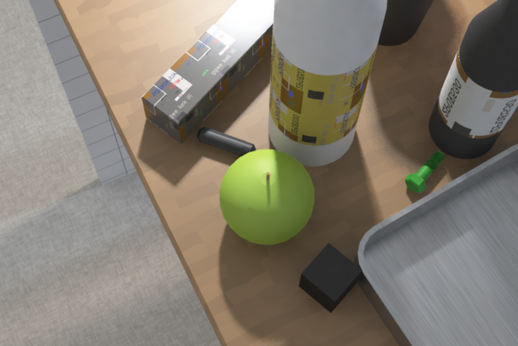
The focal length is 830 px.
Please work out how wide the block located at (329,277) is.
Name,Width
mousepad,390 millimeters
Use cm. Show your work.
Distance ≈ 64.3 cm
Endpoints: (311, 262), (348, 293)
Size in the image = √((348 - 311)² + (293 - 262)²) = 48 px
True size = distance · size in the image / focal length = 64.3 · 48 / 830 = 3.7 cm
